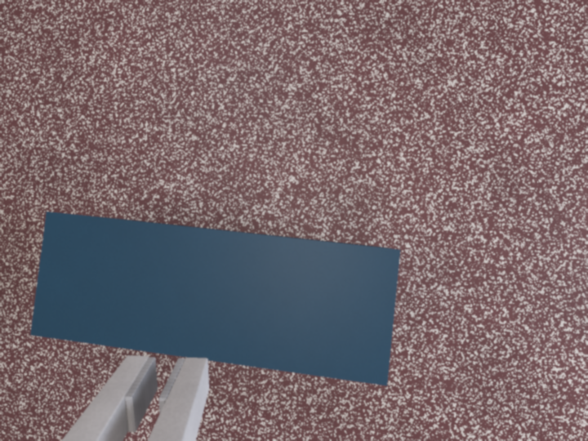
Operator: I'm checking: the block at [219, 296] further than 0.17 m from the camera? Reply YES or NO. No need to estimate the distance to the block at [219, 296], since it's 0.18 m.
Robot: YES
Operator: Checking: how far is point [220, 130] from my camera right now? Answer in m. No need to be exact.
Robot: approximately 0.25 m
